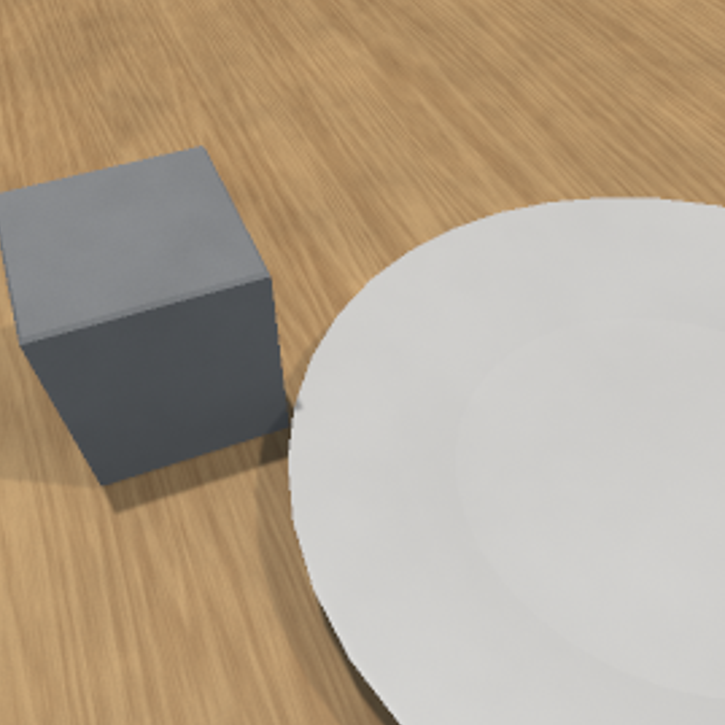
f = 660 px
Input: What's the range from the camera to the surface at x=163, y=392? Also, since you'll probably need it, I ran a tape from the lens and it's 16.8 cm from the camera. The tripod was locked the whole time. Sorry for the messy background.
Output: 16.8 cm.
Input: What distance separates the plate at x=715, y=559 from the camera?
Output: Approx. 16.7 cm.
